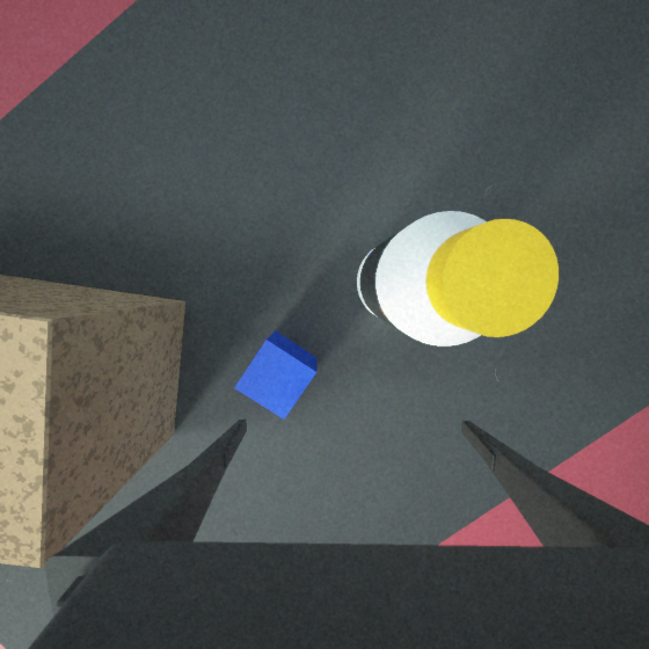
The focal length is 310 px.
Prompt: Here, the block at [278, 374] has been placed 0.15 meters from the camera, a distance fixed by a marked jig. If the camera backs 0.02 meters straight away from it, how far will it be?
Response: 0.17 meters

